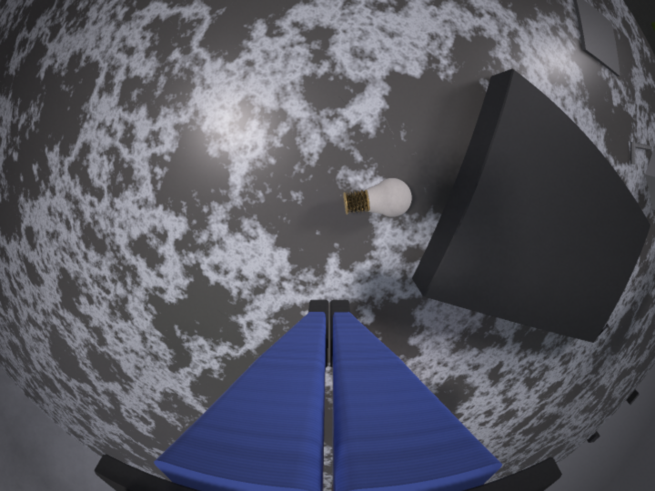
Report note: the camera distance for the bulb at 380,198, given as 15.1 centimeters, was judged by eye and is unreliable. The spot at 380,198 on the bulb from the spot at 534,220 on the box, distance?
9.5 centimeters.
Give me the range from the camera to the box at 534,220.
12.4 centimeters.
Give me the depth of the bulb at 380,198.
12.8 centimeters.
